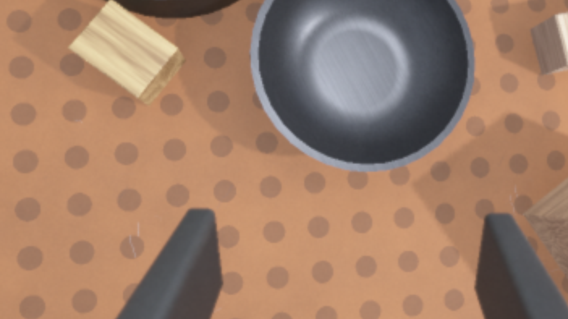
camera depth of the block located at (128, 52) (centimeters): 20.6
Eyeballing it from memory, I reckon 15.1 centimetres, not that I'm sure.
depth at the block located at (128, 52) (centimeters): 20.6
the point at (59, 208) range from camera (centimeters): 22.3
